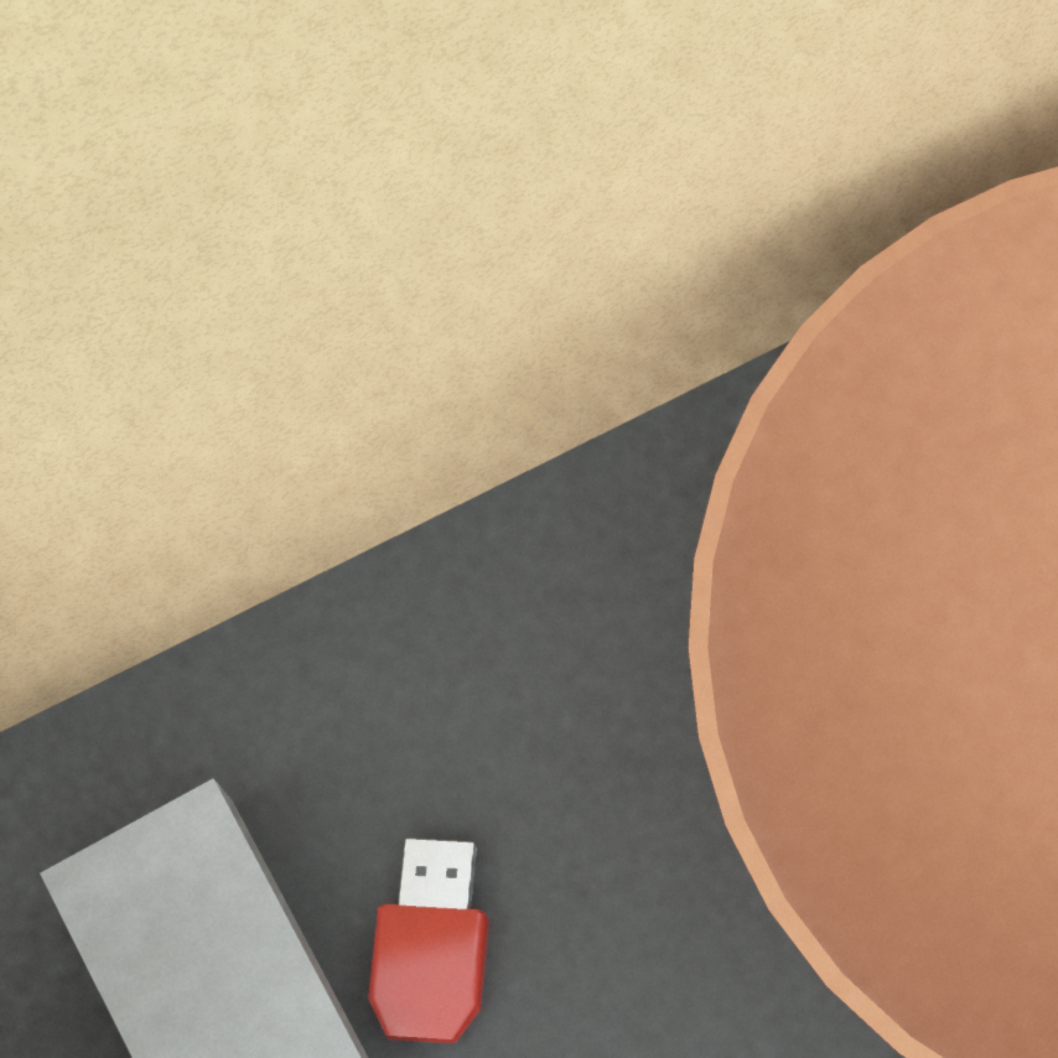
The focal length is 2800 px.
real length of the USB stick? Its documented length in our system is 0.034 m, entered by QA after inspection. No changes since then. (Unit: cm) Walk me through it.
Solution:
Physical size = 3.4 cm (your figure)
There's nothing to calculate: the length is 3.4 cm.
